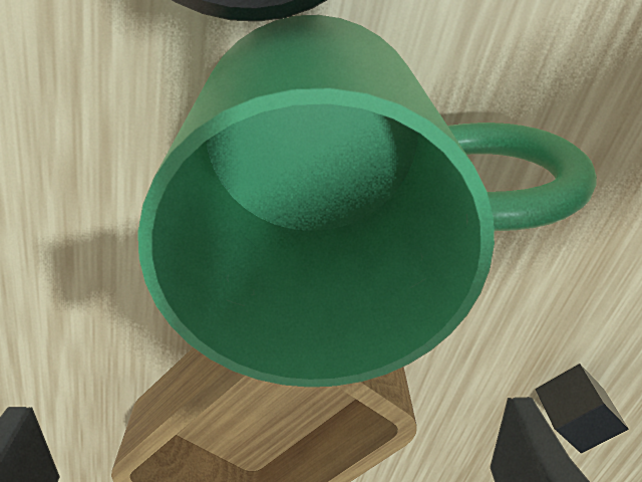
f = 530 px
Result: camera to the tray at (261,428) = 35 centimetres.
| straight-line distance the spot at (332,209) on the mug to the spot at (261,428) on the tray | 17 centimetres |
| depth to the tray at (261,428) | 35 centimetres |
